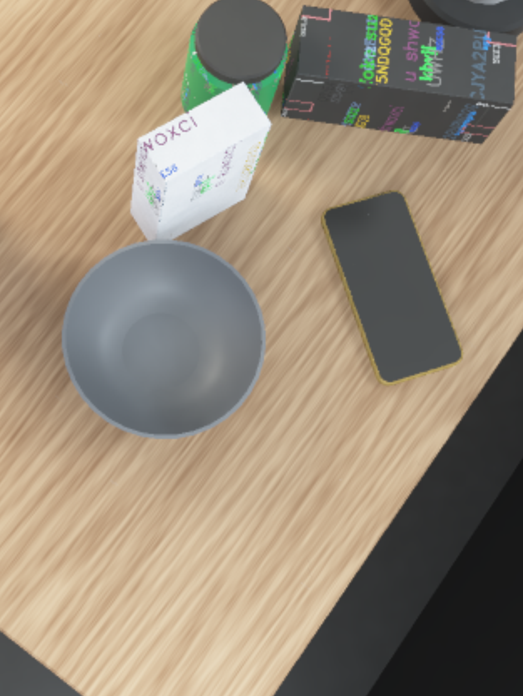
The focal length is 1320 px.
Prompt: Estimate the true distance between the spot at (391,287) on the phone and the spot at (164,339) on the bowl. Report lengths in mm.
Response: 190 mm

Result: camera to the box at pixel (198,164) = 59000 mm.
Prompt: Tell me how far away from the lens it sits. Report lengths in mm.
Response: About 907 mm, going by the photo. Is 59000 mm a typo?

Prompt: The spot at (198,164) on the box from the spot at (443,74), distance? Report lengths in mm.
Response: 241 mm

